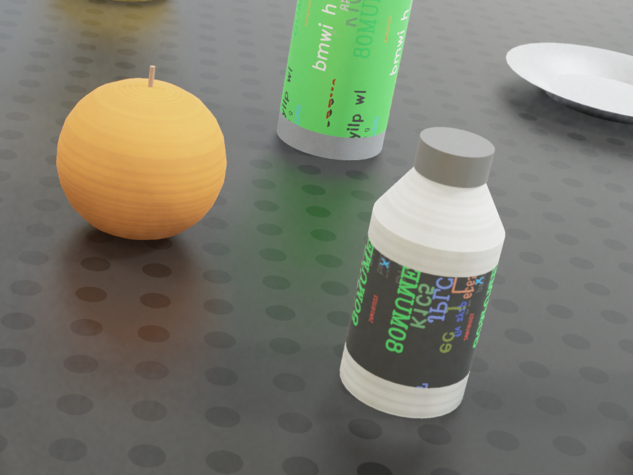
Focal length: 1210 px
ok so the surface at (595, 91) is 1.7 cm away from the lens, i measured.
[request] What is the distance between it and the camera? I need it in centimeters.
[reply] 1.7 cm can't be right. It looks like about 94 cm.
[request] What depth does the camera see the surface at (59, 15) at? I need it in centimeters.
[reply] 90 cm
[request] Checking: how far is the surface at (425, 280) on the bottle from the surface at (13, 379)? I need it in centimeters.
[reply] 17 cm
